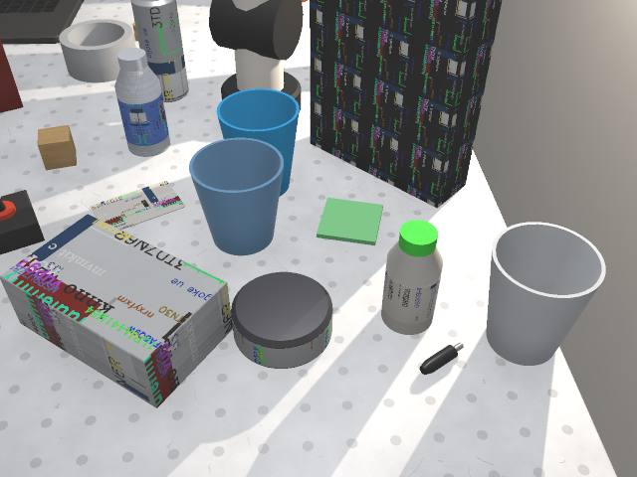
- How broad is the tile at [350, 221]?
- 5.8 cm
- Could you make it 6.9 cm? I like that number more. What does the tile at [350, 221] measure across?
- 5.8 cm
